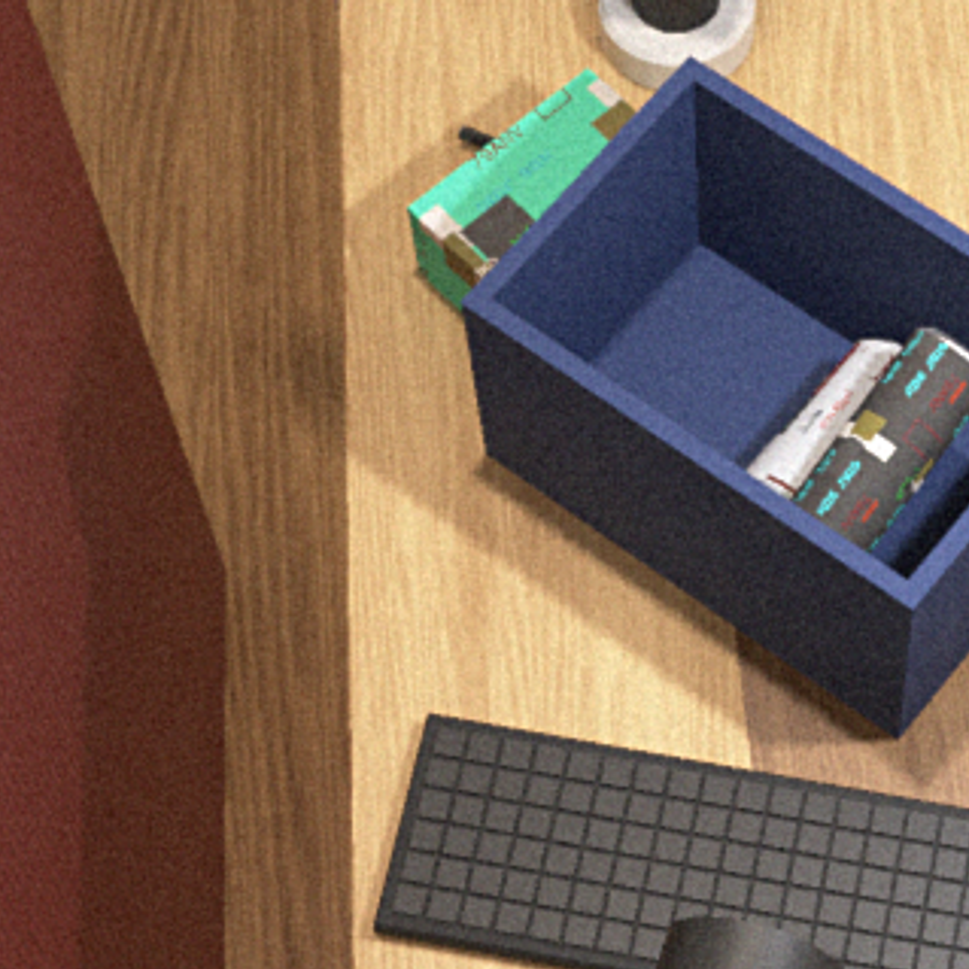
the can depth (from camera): 1.67 m
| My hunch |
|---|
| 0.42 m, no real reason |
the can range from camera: 1.67 m
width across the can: 0.05 m
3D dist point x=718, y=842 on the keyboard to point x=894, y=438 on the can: 0.24 m
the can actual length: 0.12 m
